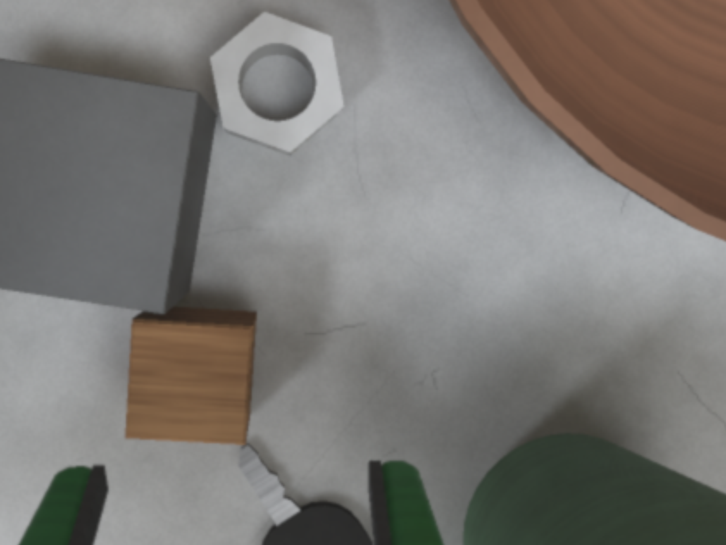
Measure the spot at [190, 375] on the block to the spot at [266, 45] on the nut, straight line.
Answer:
7 cm
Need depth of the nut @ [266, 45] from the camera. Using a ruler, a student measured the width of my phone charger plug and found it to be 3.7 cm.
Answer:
17.2 cm
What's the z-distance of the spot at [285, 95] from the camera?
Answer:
18.5 cm
